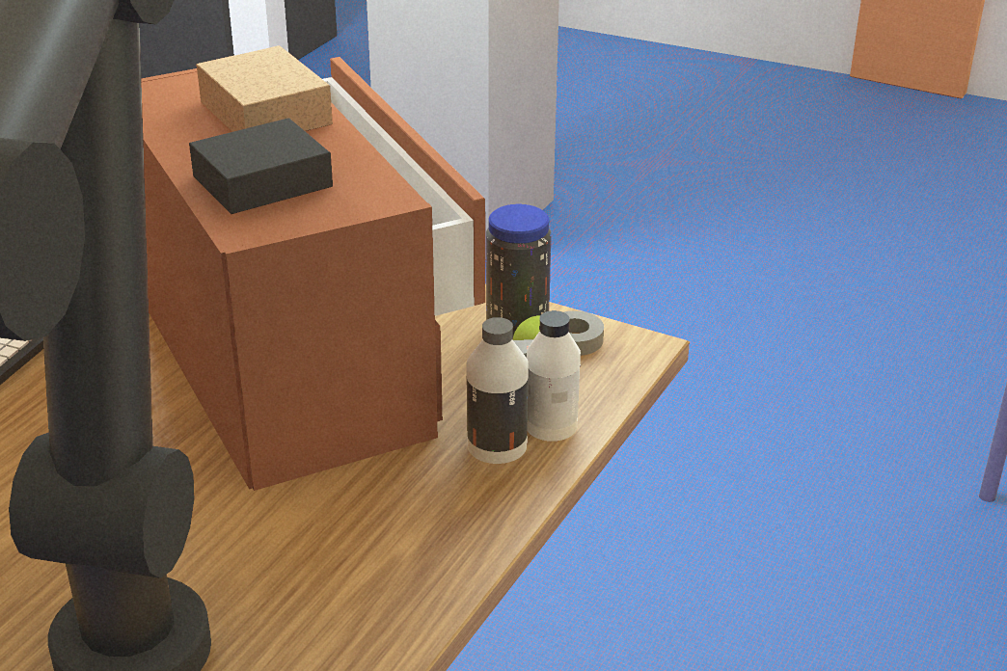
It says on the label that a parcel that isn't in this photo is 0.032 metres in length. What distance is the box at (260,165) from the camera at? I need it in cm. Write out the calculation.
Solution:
Real span: about 12.5 cm
Endpoints: (198, 181), (325, 149)
Span in the image = sqrt((325 - 198)^2 + (181 - 149)^2) = 131 px
Focal length: about 1500 px
Distance from the camera = focal length * real span / span in the image = 1500 * 12.5 / 131 = 143.1 cm
